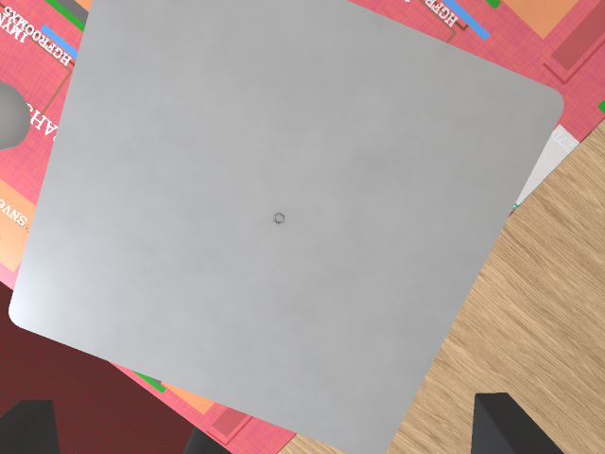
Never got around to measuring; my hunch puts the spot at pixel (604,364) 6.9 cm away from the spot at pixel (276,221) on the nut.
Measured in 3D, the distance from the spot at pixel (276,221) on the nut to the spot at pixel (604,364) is 113.7 cm.
